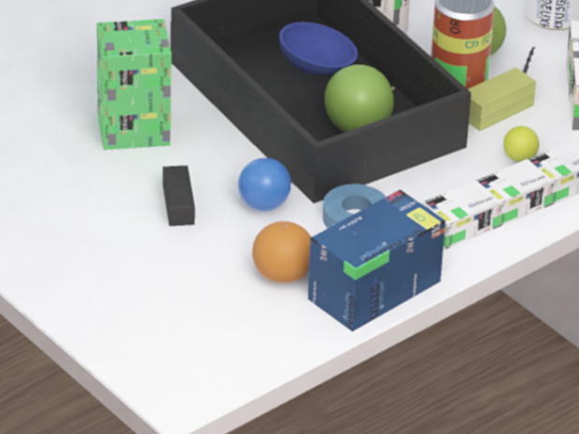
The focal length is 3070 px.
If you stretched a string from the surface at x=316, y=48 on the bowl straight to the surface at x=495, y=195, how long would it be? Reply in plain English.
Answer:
roughly 0.31 metres
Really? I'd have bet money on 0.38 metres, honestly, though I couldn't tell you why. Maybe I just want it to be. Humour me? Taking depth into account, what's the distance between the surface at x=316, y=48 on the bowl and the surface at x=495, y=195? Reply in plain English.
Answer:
Estimated: 0.31 metres.
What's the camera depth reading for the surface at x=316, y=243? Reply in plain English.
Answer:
That's 3.09 metres.
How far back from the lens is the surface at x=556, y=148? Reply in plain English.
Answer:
Maybe 3.31 metres.
